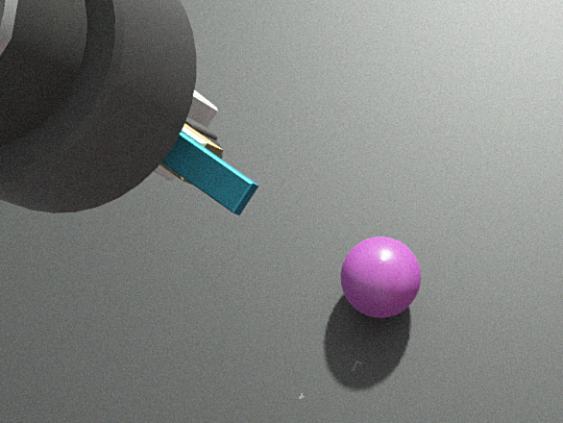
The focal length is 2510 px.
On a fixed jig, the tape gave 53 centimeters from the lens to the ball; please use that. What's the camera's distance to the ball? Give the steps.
Depth ≈ 53.0 cm, as given
Answer: 53.0 cm
